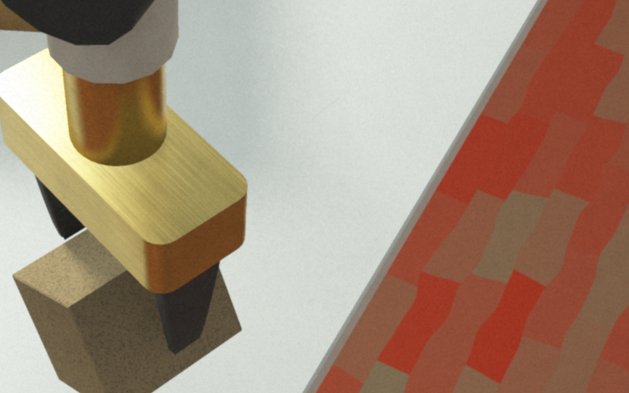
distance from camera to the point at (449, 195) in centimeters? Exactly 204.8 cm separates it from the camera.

204.8 centimetres.

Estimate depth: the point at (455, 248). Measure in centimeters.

Approx. 198.7 centimetres.

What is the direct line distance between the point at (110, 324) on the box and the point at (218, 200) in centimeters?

Approx. 11.9 centimetres.

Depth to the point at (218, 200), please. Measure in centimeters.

Approx. 61.7 centimetres.

